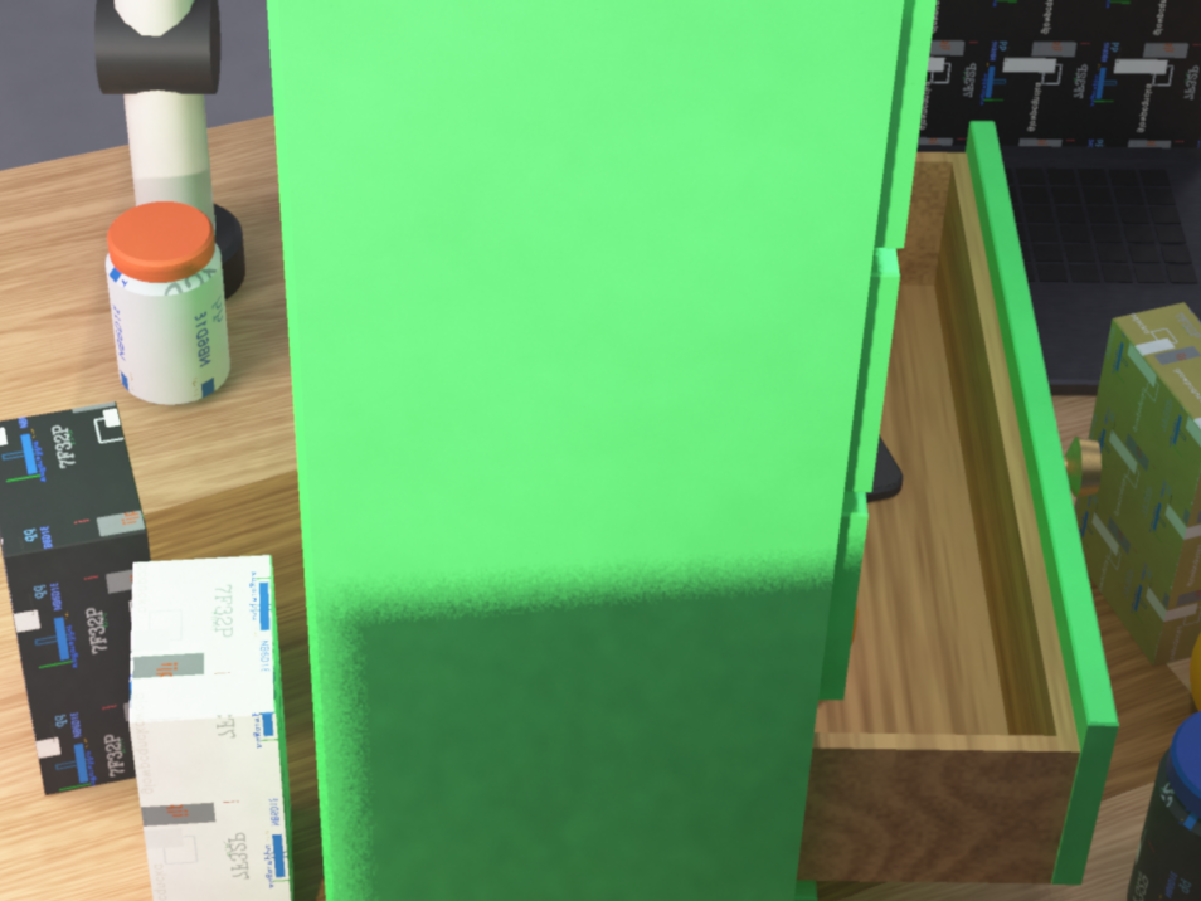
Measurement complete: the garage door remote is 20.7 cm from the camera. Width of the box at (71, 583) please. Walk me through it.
Distance ≈ 119.8 cm
Edge pixels: (11, 610), (133, 589)
Size in the image = √((133 − 11)² + (610 − 589)²) = 124 px
Focal length ≈ 2670 px
Physical size = distance × size in the image ÷ focal length = 119.8 × 124 ÷ 2670 = 5.6 cm
